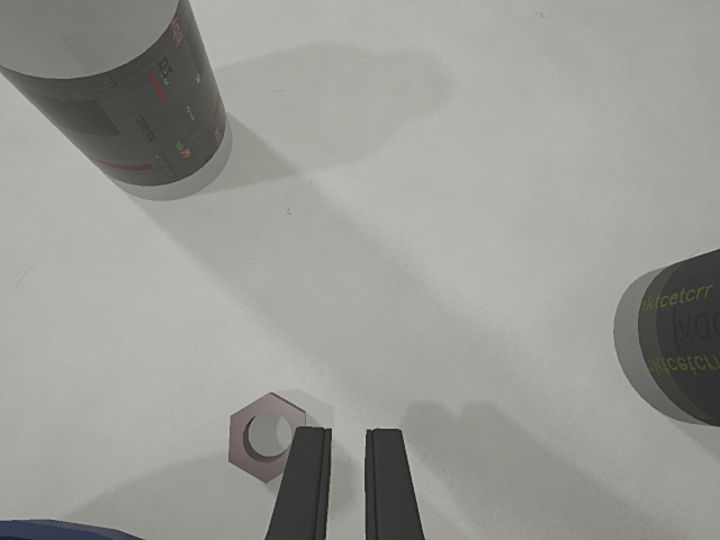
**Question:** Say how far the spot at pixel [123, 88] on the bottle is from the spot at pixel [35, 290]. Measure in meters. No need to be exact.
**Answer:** about 0.1 m

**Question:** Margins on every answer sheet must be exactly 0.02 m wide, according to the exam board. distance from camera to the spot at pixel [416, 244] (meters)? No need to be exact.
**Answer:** about 0.19 m

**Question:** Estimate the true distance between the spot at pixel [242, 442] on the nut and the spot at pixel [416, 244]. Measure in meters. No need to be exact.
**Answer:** about 0.1 m

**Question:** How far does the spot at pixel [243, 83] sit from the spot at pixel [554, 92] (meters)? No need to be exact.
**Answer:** about 0.15 m

